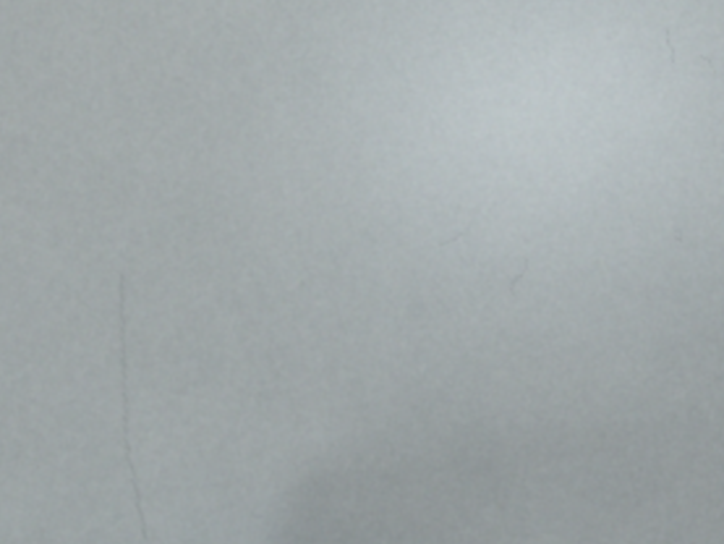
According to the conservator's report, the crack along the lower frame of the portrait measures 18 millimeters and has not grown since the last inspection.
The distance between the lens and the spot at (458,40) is 141 millimeters.
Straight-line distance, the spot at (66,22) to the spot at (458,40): 44 millimeters.
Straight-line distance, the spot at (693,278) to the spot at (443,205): 36 millimeters.
